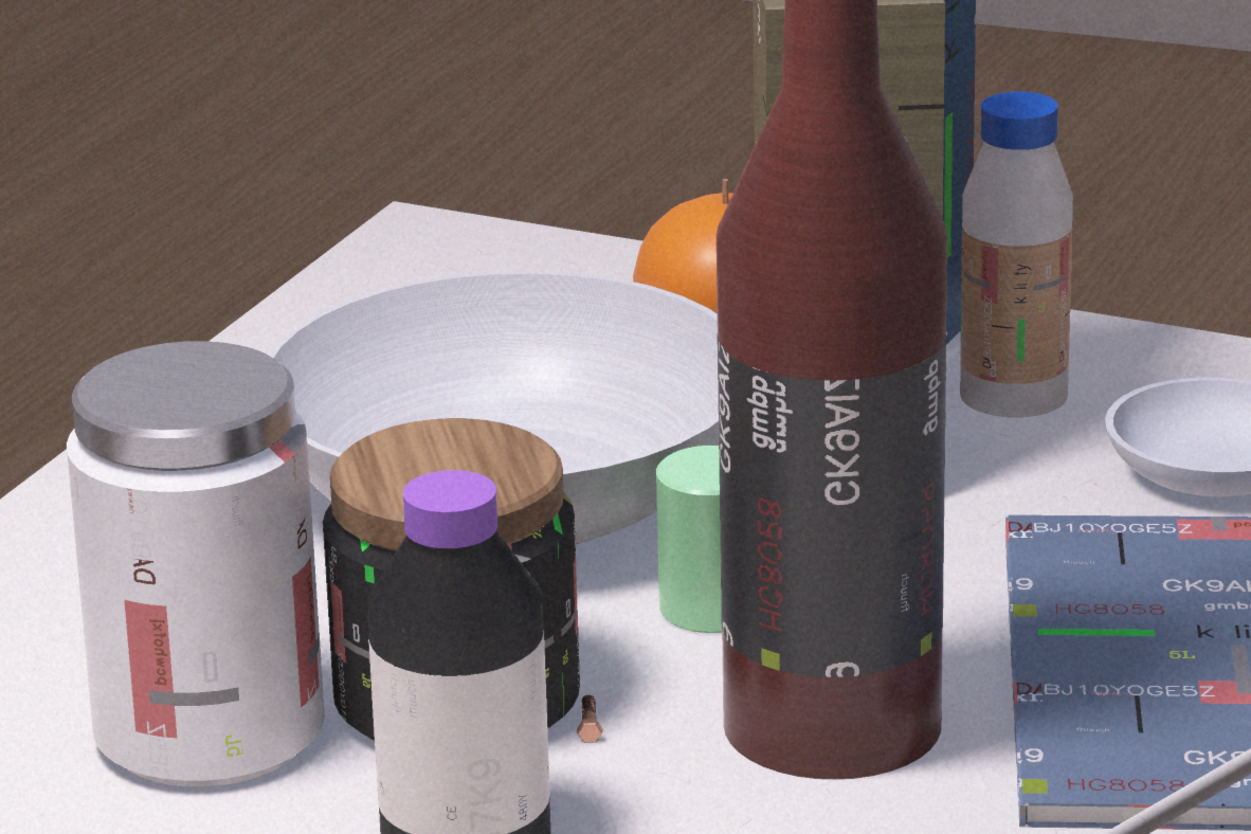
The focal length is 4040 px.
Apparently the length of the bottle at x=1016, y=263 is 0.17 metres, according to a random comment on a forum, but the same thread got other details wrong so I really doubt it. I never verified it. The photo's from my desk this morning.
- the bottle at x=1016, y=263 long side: 0.13 metres.
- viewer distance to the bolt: 1.4 metres.
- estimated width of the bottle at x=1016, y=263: 0.04 metres.
